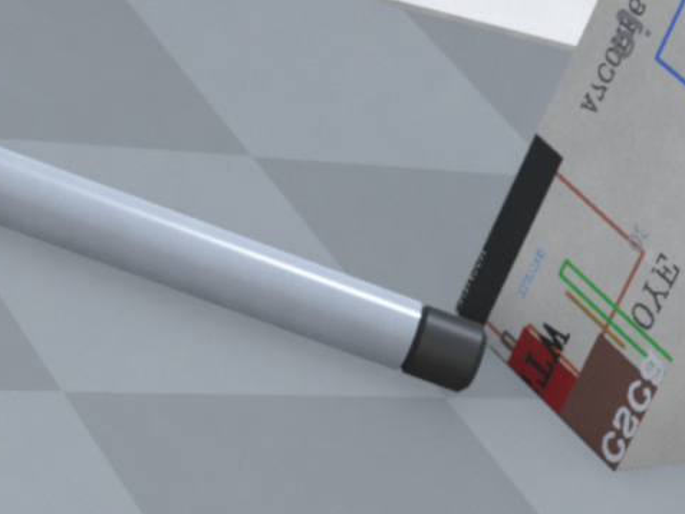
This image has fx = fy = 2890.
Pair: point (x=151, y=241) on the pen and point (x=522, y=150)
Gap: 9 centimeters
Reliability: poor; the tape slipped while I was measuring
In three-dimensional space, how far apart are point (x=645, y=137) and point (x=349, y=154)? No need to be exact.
7 centimeters
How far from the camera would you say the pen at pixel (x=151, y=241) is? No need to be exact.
36 centimeters
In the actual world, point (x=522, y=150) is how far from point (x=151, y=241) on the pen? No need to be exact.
10 centimeters
